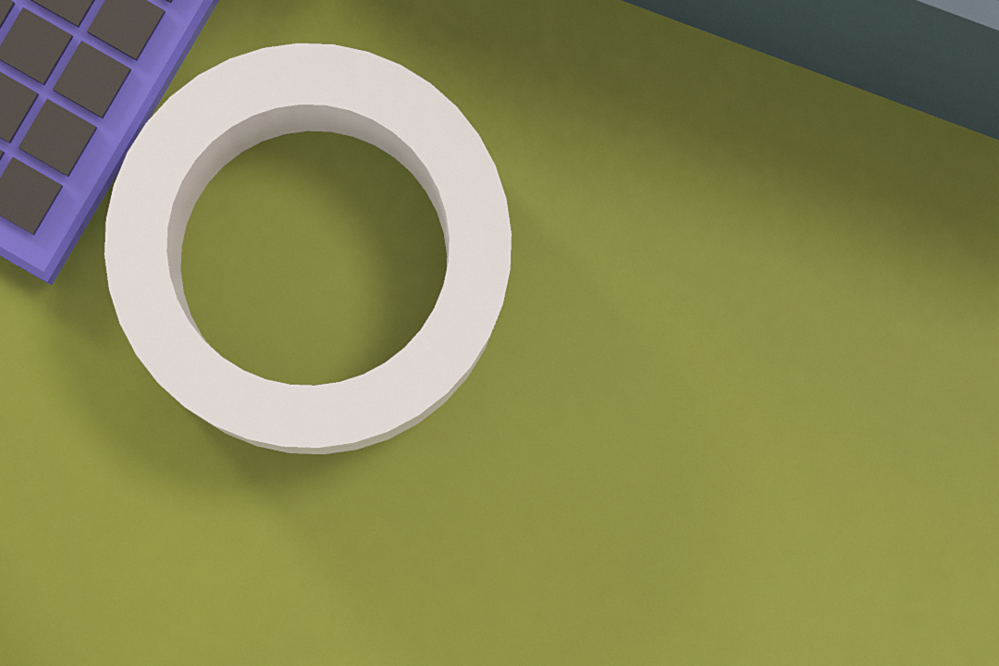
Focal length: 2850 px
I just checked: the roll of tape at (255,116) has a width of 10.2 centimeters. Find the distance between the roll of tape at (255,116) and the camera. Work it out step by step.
Physical size ≈ 10.2 cm (as stated)
Opposite edges: (137, 139), (481, 354)
Size in pixels = √((481 - 137)² + (354 - 139)²) = 406 px
Depth = focal length × physical size / size in pixels = 2850 × 10.2 / 406 = 71.6 cm
